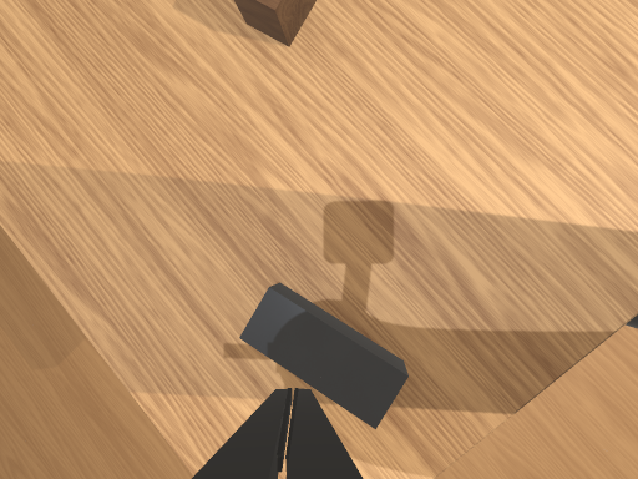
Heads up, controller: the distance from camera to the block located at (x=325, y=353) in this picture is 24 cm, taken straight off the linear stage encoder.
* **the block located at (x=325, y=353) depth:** 24 cm
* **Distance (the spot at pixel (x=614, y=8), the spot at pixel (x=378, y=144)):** 19.7 cm
